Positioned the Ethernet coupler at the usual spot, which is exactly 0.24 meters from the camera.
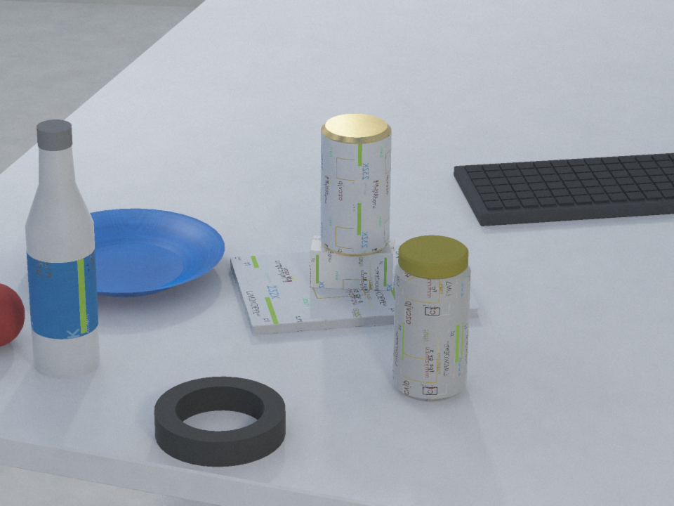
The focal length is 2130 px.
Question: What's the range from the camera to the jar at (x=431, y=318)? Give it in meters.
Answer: 1.83 meters

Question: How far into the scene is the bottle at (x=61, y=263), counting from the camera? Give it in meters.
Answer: 1.86 meters

